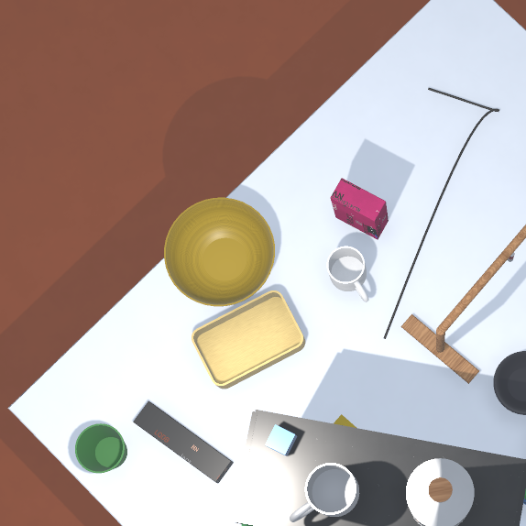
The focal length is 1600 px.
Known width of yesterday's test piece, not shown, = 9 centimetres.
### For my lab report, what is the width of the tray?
Around 18 centimetres

